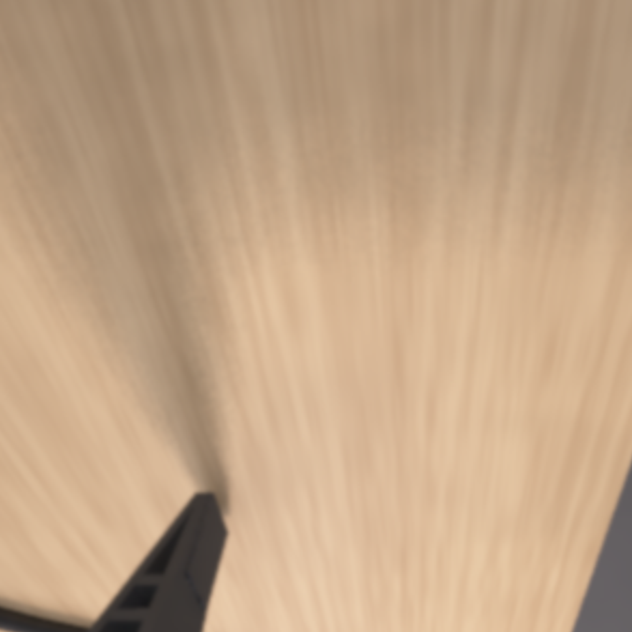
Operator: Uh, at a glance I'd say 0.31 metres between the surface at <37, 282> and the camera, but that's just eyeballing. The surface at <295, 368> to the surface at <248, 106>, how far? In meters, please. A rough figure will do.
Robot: ~0.04 metres
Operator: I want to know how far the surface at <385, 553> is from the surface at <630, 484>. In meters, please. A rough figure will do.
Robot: ~0.06 metres
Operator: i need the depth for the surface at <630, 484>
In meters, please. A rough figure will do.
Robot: ~0.1 metres
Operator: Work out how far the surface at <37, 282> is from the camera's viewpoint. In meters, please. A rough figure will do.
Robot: ~0.09 metres
